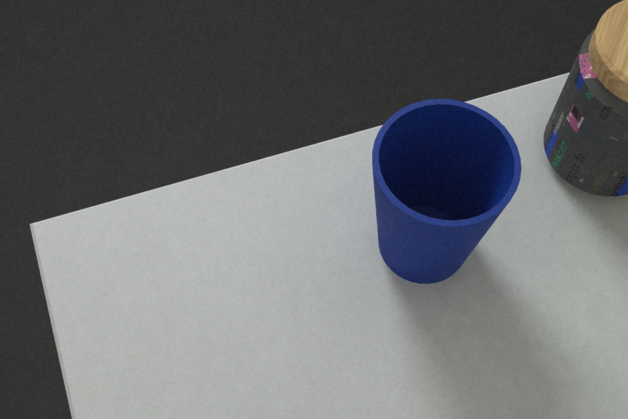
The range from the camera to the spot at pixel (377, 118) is 1357 mm.
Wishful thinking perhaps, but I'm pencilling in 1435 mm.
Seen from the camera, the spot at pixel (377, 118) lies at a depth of 1357 mm.
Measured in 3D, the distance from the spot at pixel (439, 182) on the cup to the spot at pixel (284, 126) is 906 mm.
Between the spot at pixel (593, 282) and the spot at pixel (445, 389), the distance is 98 mm.
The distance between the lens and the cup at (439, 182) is 454 mm.
